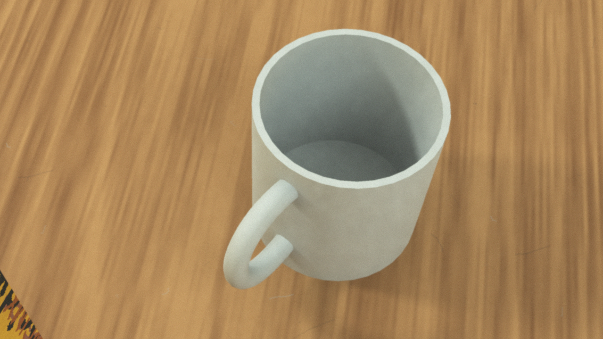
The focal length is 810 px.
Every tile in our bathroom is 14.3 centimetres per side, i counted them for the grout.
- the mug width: 7.2 centimetres
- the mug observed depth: 39.8 centimetres
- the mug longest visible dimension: 11 centimetres
